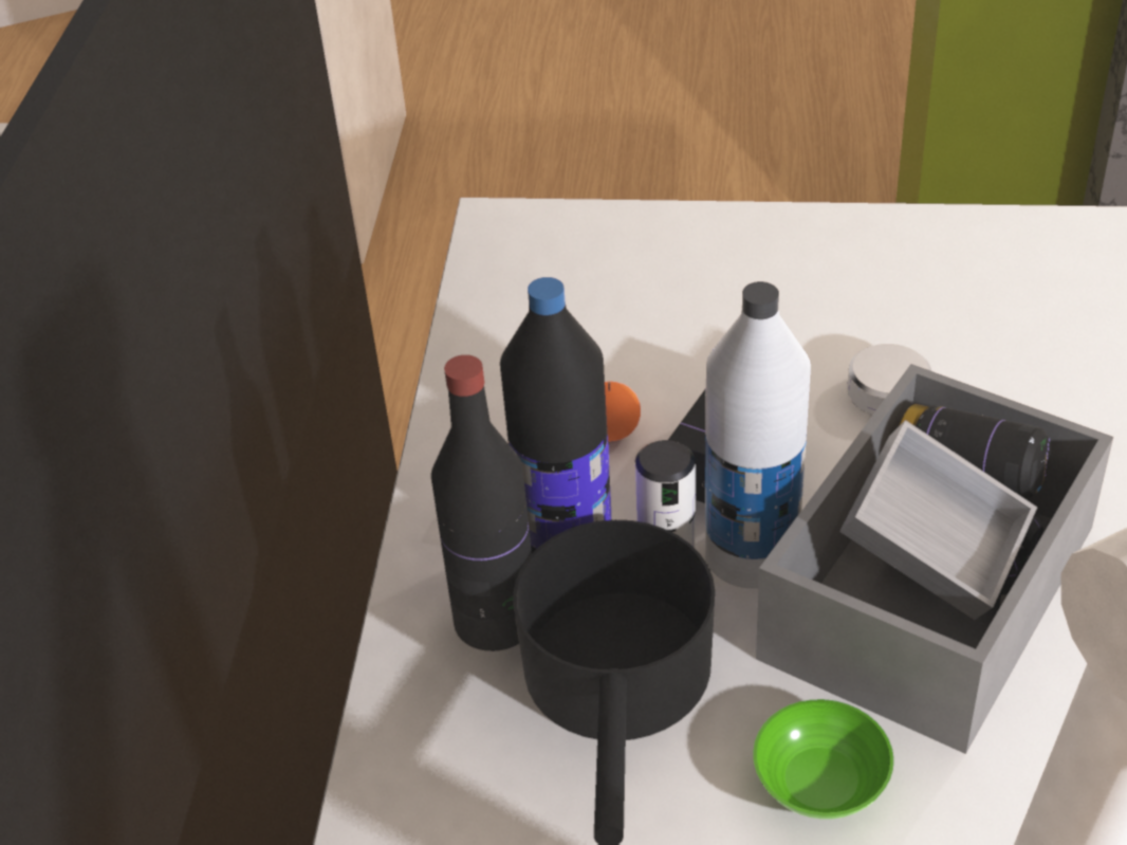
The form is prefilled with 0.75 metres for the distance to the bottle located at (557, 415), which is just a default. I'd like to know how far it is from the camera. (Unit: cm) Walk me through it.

Actual span: about 8.5 cm
Endpoints: (505, 418), (605, 407)
Span in pixels = sqrt((605 - 505)^2 + (418 - 407)^2) = 101 px
Focal length: about 1650 px
Distance from the camera = focal length * actual span / span in pixels = 1650 * 8.5 / 101 = 138.9 cm
